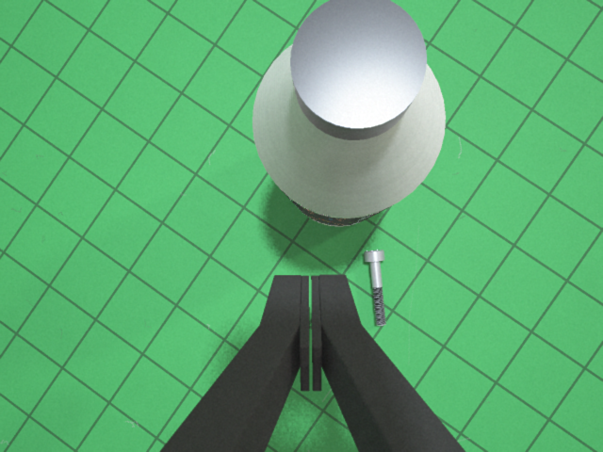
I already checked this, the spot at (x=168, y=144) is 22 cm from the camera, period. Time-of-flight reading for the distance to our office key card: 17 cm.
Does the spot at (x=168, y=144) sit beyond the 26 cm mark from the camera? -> nope
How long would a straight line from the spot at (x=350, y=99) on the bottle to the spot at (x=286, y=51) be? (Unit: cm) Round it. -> 5 cm
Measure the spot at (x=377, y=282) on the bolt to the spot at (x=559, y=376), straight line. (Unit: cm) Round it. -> It comes to 9 cm.
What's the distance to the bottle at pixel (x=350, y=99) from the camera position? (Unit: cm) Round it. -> It's 8 cm away.
